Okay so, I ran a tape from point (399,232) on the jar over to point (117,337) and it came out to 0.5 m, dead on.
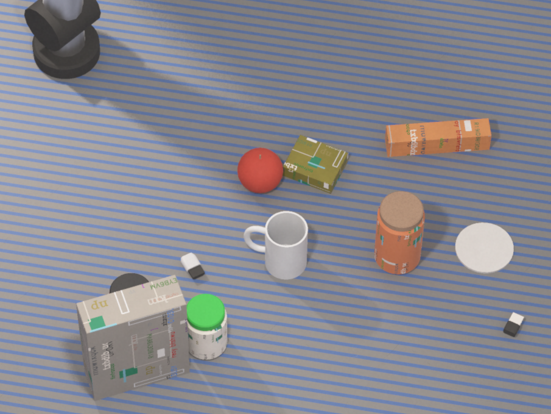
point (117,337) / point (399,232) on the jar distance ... 0.5 m
